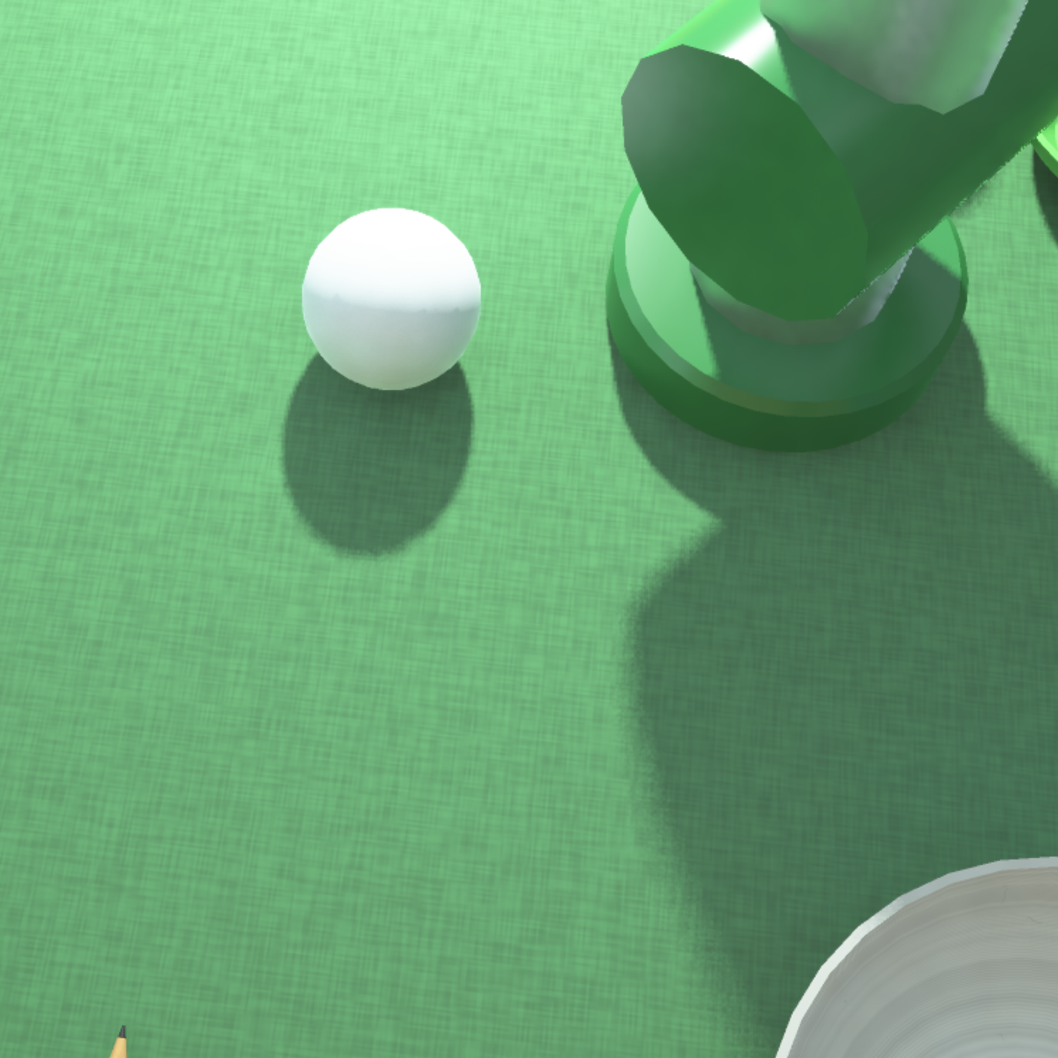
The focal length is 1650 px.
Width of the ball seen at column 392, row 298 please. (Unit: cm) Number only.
6.4
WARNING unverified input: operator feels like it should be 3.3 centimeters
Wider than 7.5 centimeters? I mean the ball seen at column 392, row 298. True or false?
False.
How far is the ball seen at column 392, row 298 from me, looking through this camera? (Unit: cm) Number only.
58.2
